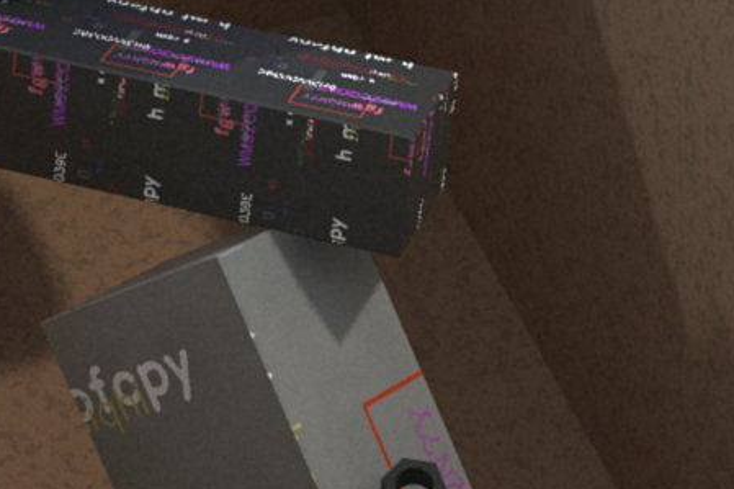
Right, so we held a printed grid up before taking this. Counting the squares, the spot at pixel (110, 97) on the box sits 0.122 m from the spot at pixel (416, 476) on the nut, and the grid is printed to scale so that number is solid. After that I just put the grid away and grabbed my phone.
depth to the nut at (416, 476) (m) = 1.008
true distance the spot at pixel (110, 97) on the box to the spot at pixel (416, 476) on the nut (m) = 0.122
